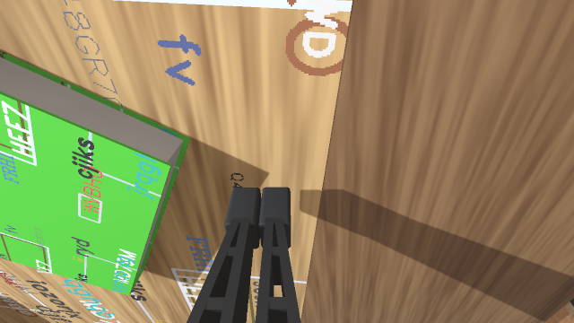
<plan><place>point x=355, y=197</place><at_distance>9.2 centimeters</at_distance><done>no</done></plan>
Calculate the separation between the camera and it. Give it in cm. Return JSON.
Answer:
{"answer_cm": 11.1}
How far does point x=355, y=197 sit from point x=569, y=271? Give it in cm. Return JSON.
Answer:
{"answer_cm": 12.3}
